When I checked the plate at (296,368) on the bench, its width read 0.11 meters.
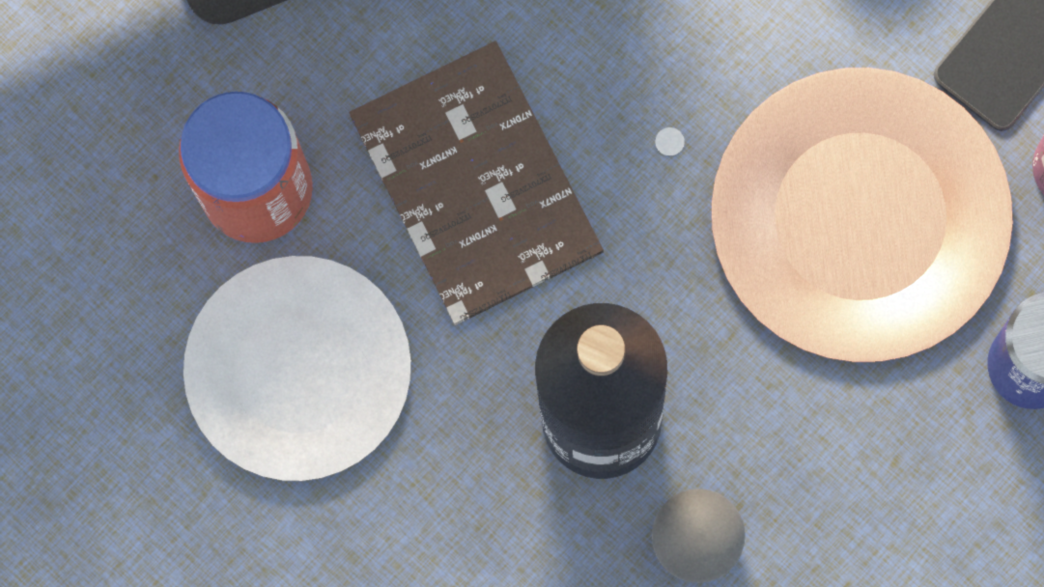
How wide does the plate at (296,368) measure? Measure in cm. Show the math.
True span ≈ 11.0 cm (your figure)
So the width is 11.0 cm.
